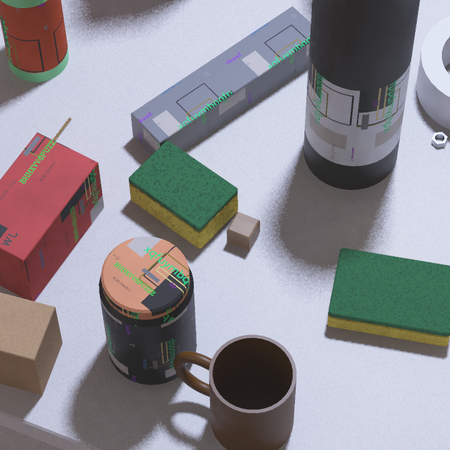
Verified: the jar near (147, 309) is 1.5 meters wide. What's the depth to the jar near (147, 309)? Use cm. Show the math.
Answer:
1.5 meters can't be right, so I'll go by the picture.
Physical span ≈ 7.6 cm
Edges: (102, 313), (194, 308)
Apparent span = √((194 - 102)² + (313 - 308)²) = 92 px
Focal length ≈ 1620 px
Distance = focal length · physical span / apparent span = 1620 · 7.6 / 92 = 133.8 cm
